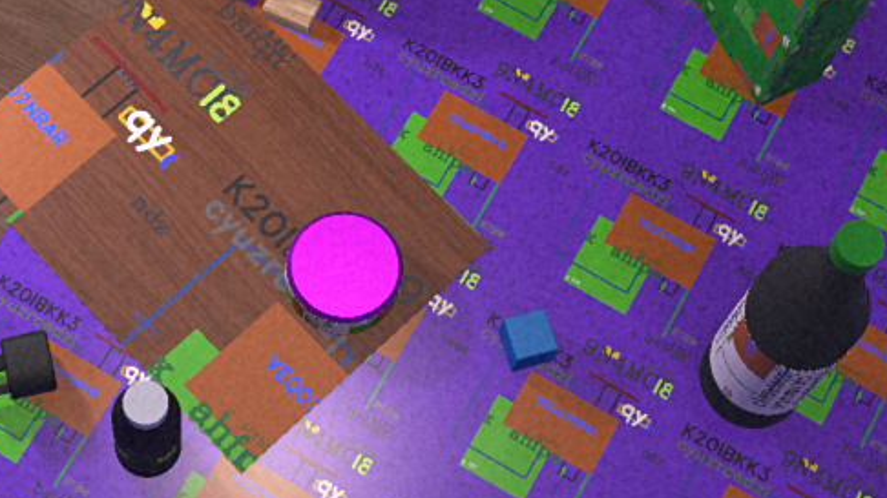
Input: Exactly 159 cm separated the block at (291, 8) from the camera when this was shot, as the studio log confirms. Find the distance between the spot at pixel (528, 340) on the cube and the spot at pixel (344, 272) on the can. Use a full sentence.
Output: In the real scene, the spot at pixel (528, 340) on the cube and the spot at pixel (344, 272) on the can are separated by 13 cm, point to point.
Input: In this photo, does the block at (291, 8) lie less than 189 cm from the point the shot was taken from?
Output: yes
